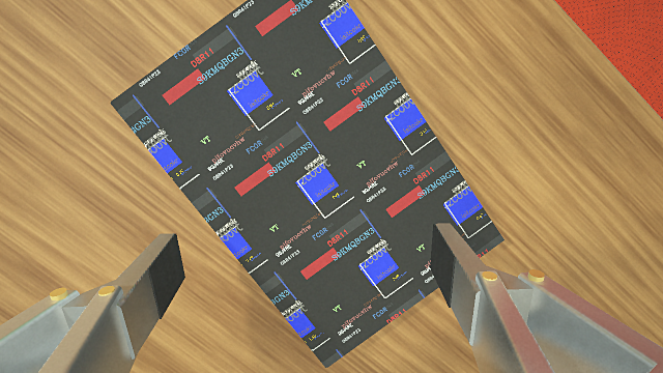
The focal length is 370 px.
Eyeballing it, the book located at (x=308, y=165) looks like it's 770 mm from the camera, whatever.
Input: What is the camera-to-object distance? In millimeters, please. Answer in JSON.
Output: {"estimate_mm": 184}
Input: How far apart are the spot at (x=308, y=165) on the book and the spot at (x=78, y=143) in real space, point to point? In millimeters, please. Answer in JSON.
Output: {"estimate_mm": 120}
